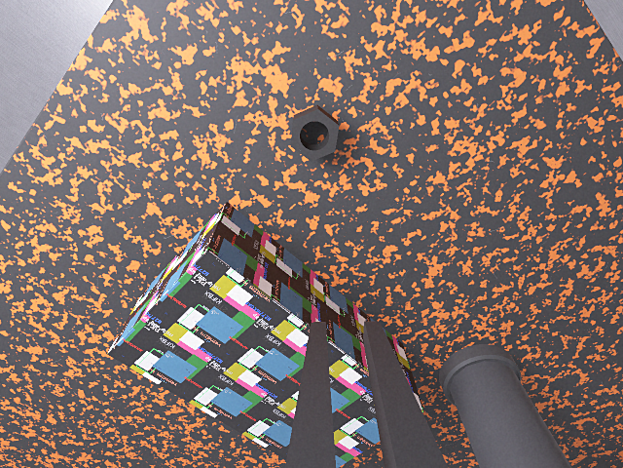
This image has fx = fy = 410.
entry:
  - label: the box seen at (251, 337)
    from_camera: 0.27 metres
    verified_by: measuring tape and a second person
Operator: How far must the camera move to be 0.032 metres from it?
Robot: 0.238 metres
